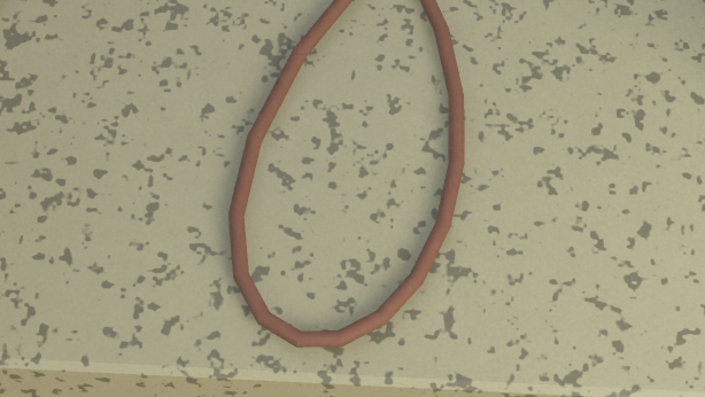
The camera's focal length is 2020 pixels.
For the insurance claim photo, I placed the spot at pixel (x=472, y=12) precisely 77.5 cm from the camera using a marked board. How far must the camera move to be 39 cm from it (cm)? 38.5
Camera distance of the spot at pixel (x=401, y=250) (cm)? 71.9
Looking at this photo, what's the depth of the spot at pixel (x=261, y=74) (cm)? 75.7
